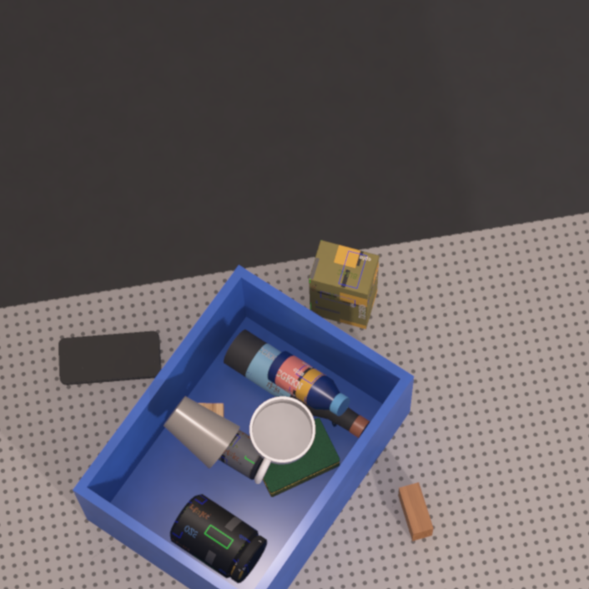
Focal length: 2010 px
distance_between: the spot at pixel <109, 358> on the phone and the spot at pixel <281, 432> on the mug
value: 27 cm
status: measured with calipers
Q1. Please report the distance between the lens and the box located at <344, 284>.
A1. roughly 252 cm

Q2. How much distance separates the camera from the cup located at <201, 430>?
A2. roughly 243 cm

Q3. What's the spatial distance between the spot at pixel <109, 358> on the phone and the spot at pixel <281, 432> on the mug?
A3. 27 cm

